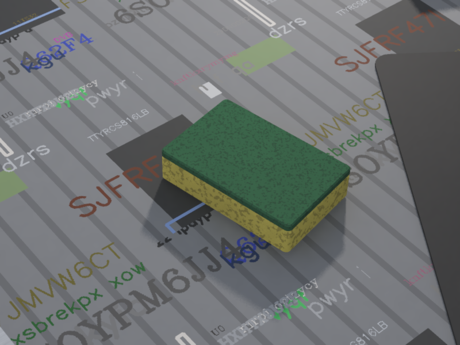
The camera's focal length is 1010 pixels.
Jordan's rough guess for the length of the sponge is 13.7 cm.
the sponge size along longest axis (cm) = 11.4
